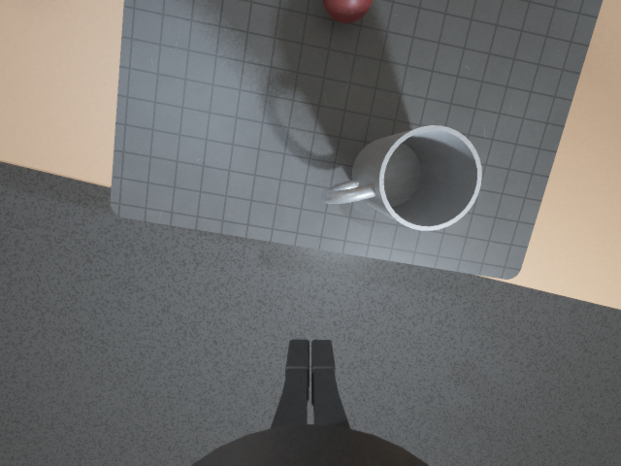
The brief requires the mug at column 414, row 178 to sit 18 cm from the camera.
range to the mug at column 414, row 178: 34 cm.
